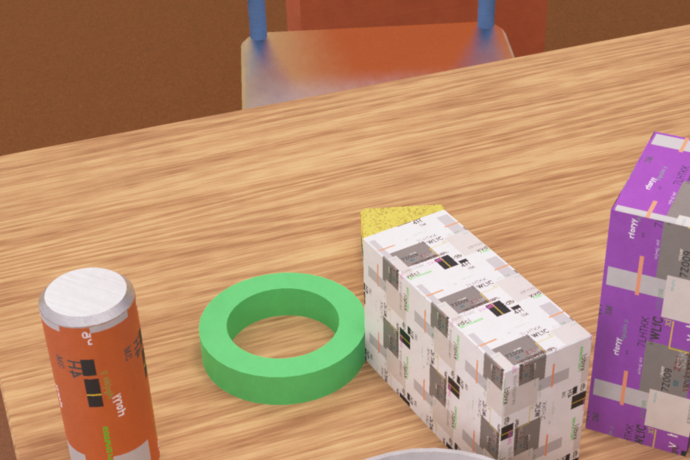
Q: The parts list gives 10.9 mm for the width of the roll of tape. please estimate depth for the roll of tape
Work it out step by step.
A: 10.9 mm can't be right, so I'll go by the picture.
Actual size ~ 10.9 cm
Endpoints: (200, 340), (364, 337)
Size in pixels = sqrt((364 - 200)**2 + (340 - 337)**2) = 164 px
Focal length ~ 1300 px
Depth = focal length * actual size / size in pixels = 1300 * 10.9 / 164 = 86.4 cm
